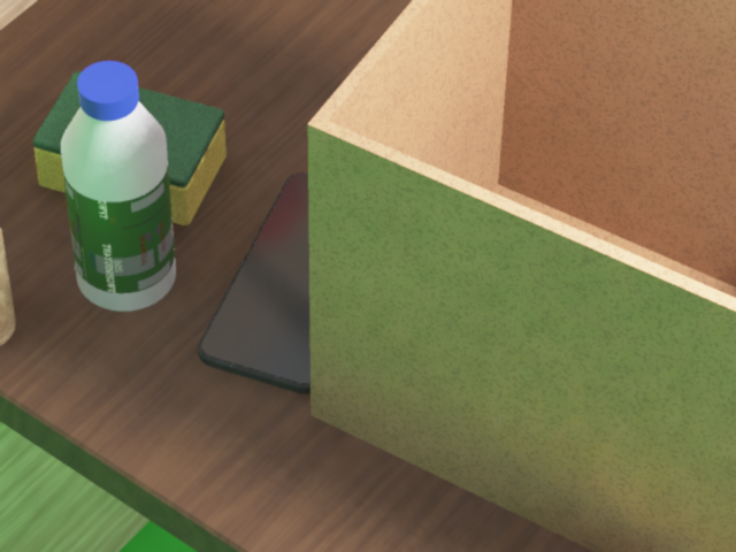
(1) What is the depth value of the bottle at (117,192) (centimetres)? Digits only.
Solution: 125.5
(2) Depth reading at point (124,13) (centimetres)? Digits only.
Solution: 147.9
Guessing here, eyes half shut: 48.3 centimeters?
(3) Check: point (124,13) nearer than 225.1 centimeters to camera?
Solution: yep
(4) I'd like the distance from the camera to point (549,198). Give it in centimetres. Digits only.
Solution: 137.2
